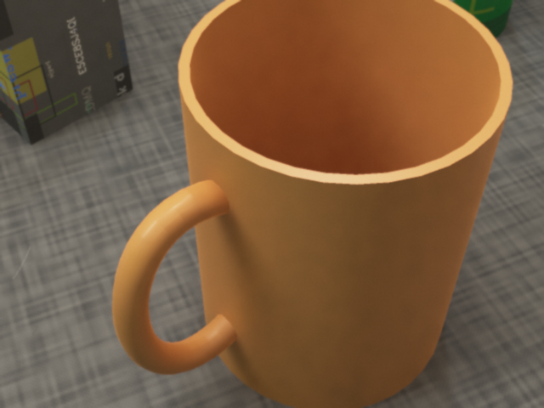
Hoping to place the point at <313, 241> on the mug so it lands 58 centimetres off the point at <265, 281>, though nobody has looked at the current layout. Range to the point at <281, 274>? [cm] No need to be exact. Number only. 21
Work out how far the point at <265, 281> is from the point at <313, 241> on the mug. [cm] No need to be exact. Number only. 3
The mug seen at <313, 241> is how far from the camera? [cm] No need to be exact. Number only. 20
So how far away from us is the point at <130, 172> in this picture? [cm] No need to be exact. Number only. 34
